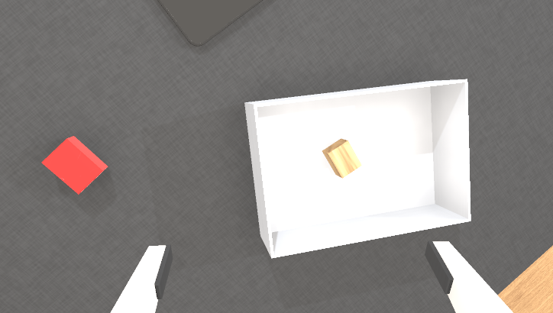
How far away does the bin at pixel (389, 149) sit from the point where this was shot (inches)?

~17.3 inches

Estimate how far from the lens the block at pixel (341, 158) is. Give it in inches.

~16.1 inches

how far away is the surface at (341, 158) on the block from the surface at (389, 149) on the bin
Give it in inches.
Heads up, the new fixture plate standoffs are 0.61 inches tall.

~2.5 inches

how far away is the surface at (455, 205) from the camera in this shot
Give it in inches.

~16.6 inches

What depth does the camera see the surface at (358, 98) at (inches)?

~16.6 inches

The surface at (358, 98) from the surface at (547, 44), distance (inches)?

~9.1 inches

